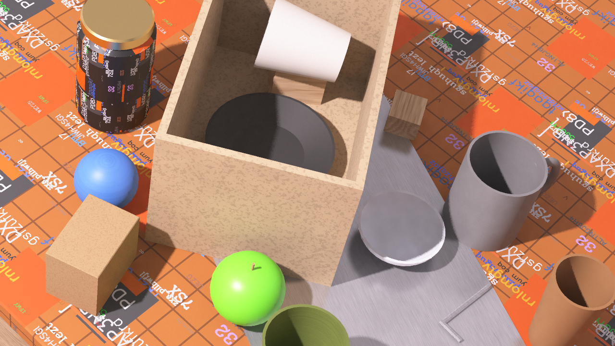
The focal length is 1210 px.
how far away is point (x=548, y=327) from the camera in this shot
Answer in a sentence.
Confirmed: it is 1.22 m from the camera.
The answer is 1.22 m.
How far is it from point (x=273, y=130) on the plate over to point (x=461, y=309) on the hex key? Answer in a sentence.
It comes to 0.29 m.
